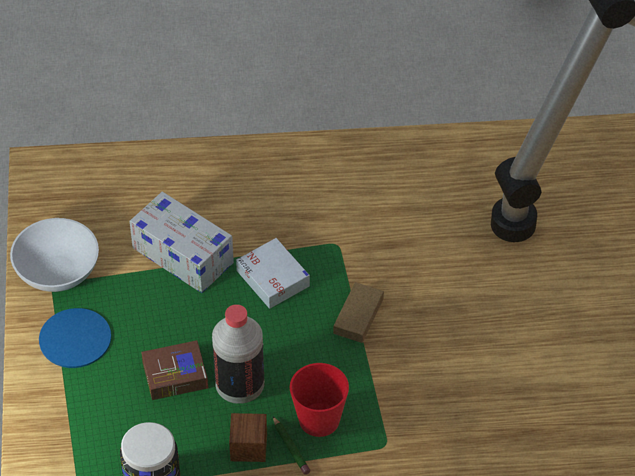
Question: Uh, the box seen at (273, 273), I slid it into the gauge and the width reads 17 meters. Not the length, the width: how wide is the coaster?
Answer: About 0.1 meters.

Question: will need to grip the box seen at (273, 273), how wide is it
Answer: Roughly 0.08 meters. The 17 meters figure must have the wrong number or unit.

